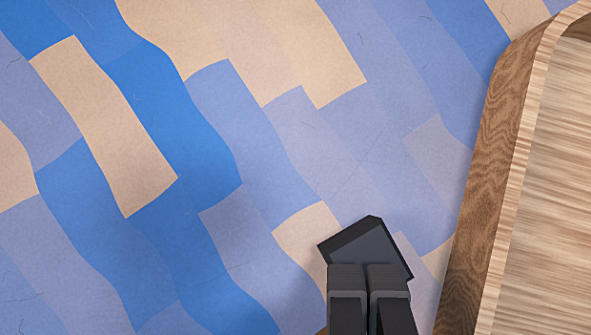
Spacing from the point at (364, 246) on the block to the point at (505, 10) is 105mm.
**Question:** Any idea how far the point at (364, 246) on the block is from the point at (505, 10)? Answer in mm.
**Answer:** 105mm

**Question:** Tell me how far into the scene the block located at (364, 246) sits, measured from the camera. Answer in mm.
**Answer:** 141mm

